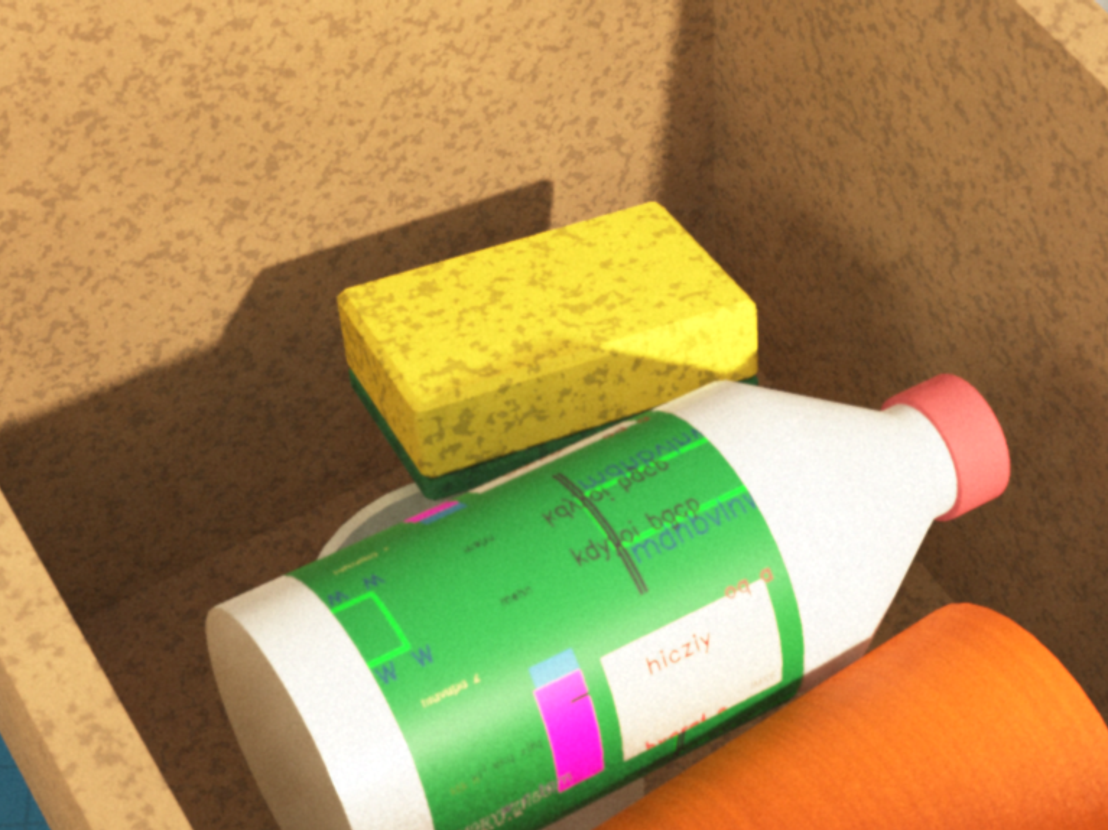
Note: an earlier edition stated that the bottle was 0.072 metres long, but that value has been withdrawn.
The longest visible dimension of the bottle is 0.175 metres.
